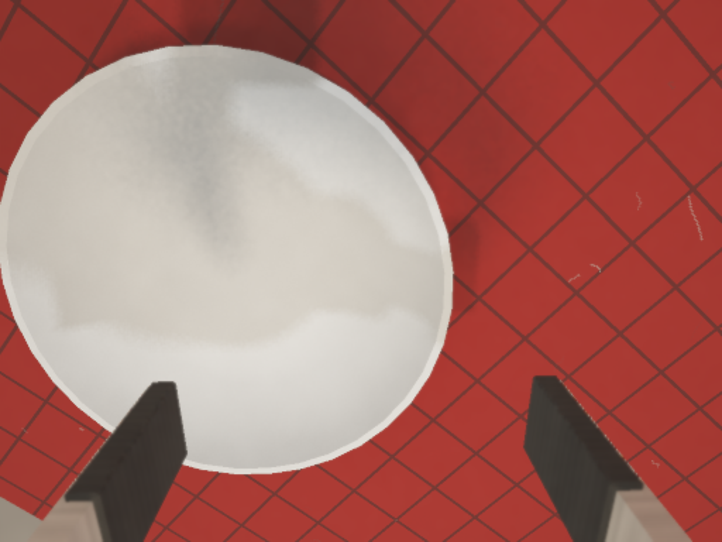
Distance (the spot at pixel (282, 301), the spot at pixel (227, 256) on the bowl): 0.03 m
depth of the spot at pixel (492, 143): 0.172 m
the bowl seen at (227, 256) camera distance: 0.185 m
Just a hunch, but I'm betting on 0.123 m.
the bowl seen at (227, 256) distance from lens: 0.185 m
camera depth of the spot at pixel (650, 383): 0.205 m
